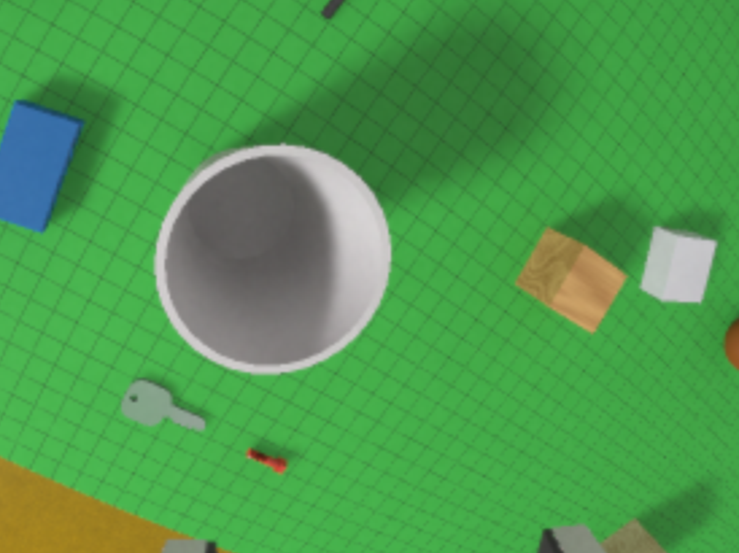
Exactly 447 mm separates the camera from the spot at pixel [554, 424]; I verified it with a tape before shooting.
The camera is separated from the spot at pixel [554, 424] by 447 mm.
